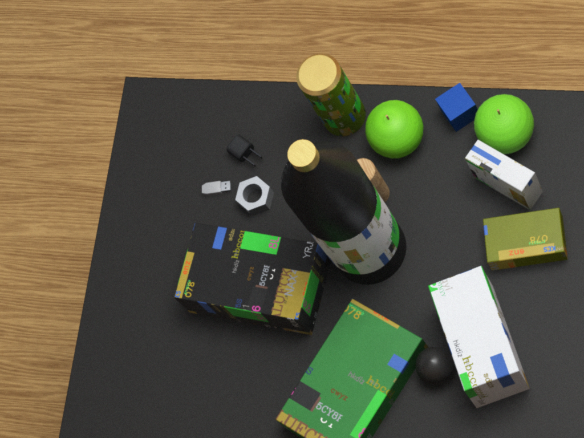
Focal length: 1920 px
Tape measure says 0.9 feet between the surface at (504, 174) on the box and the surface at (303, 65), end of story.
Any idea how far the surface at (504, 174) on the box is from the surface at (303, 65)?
It comes to 0.9 feet.

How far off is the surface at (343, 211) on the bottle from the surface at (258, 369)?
Straight line: 1 foot.

